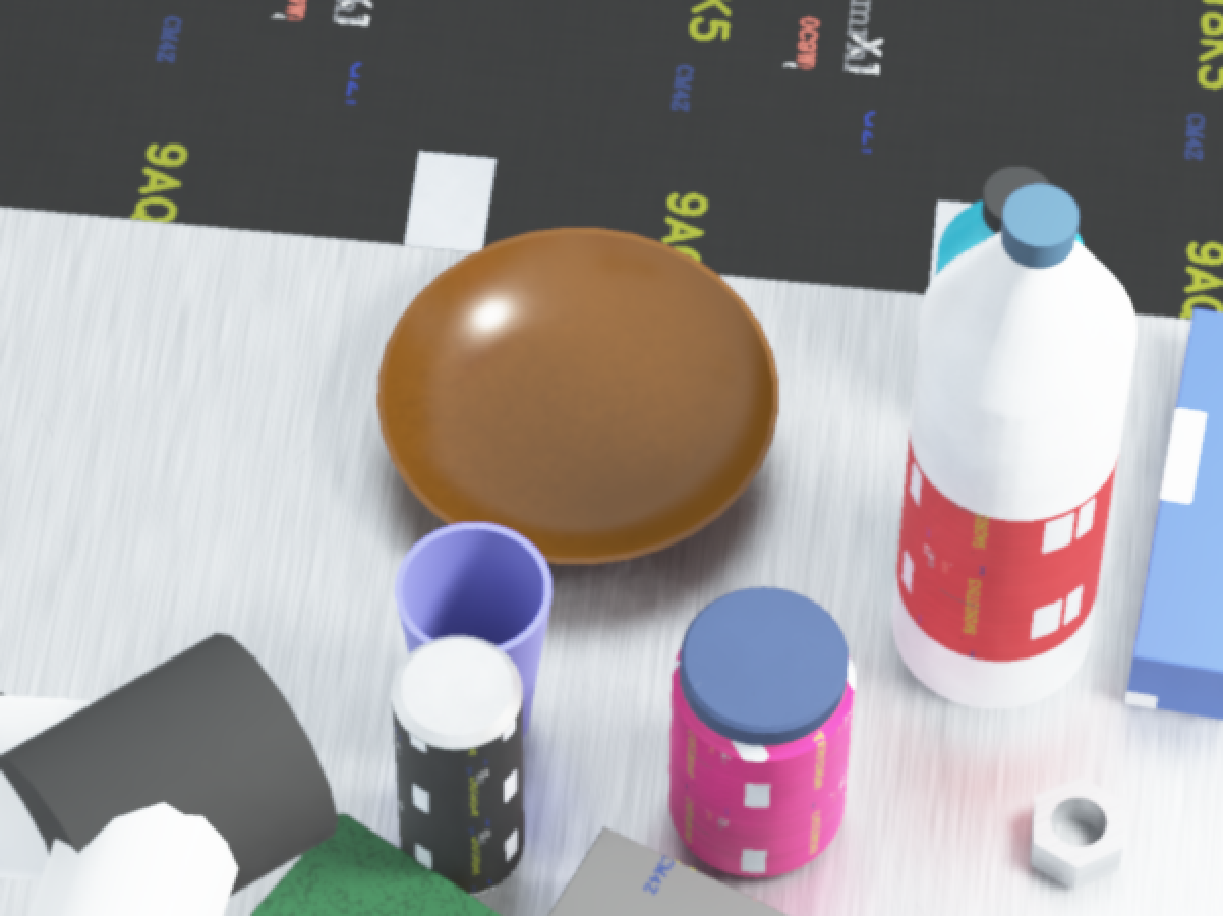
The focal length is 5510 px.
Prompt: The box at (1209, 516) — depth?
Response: 8 feet

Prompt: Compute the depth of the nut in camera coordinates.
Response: 8 feet

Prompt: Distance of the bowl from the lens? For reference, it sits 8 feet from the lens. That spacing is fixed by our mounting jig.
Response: 8 feet

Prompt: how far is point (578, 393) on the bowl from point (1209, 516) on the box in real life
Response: 1 foot

